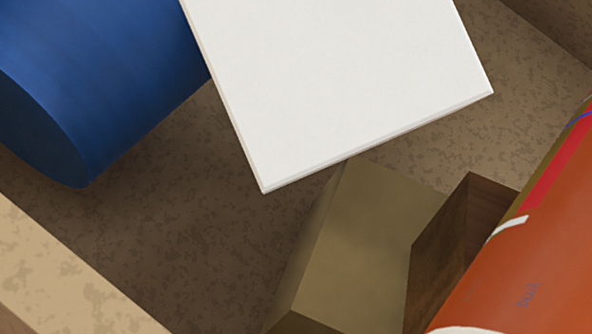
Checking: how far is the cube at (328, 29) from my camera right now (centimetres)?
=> around 21.4 cm
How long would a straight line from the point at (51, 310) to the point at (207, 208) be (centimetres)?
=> around 13.5 cm
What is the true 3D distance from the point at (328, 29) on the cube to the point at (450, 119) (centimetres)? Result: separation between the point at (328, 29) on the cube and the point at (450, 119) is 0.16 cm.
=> It looks closer to 13 cm, so I'd double-check that 0.16 cm.
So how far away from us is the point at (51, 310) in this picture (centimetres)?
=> around 17.7 cm
